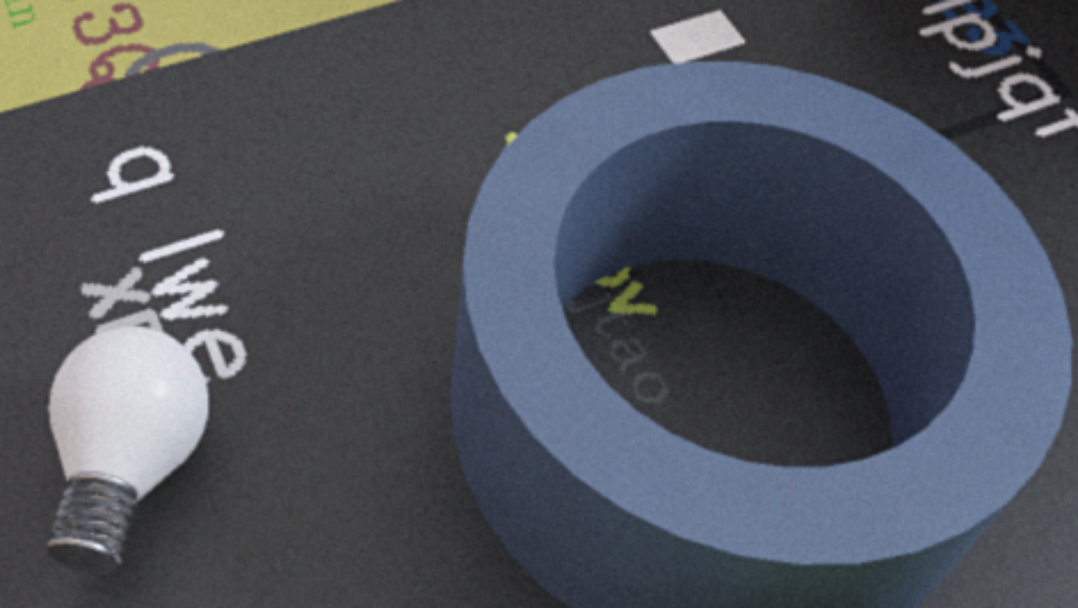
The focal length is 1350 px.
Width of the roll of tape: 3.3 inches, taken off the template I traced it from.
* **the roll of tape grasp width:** 3.3 inches.
